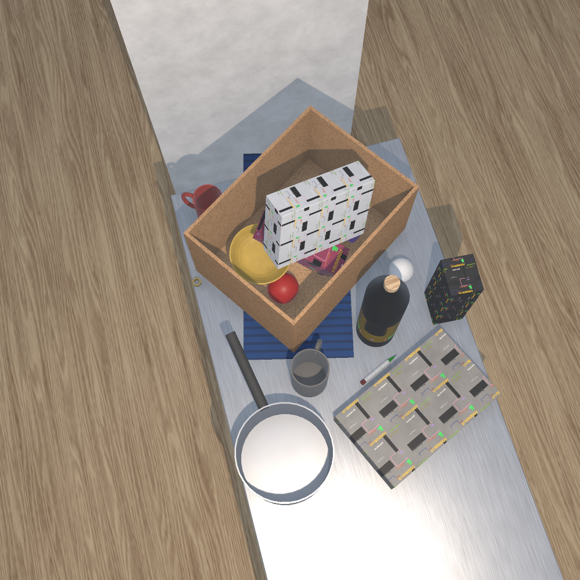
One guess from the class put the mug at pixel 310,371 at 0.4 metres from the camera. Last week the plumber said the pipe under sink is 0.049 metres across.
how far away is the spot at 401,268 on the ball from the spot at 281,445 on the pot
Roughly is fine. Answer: Approx. 0.5 metres
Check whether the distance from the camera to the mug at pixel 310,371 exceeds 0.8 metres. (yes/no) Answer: Yes
